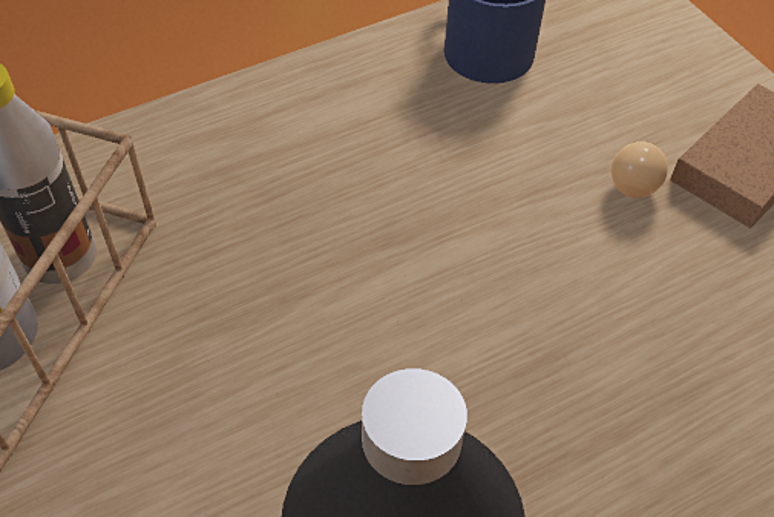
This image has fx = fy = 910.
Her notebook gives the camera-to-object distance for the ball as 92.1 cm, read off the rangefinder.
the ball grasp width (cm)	5.5
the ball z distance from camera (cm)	92.1
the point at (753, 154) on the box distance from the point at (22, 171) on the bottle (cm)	72.2
